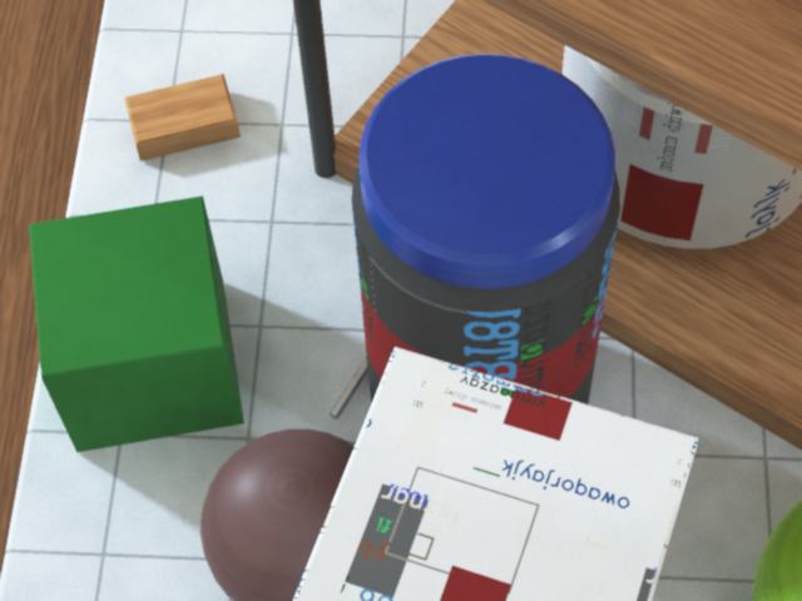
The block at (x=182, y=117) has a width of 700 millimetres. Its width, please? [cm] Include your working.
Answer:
700 millimetres can't be right, so I'll go by the picture.
Depth ≈ 58.1 cm
Edges: (175, 86), (190, 148)
Apparent size = √((190 − 175)² + (148 − 86)²) = 64 px
Focal length ≈ 1660 px
Physical size = depth × apparent size / focal length = 58.1 × 64 / 1660 = 2.2 cm
